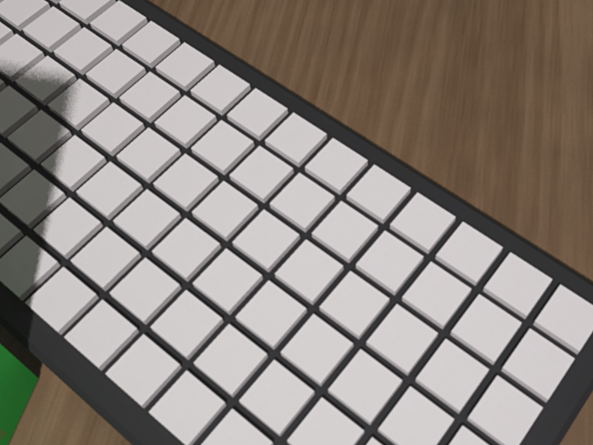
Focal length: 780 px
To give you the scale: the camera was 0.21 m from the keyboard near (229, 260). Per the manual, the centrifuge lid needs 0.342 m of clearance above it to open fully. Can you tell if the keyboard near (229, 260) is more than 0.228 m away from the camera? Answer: nope
